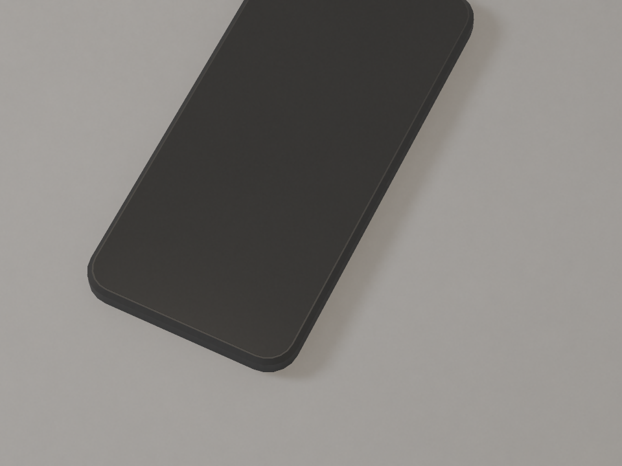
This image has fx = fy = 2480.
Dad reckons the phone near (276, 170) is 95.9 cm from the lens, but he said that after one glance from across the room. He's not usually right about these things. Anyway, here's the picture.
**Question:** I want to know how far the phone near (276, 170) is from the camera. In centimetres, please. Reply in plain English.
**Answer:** The distance from the camera to the phone near (276, 170) is 77.2 cm.

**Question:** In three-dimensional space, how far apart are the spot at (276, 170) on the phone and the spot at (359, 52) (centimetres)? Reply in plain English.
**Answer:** Going straight from the spot at (276, 170) on the phone to the spot at (359, 52) covers 5 cm.

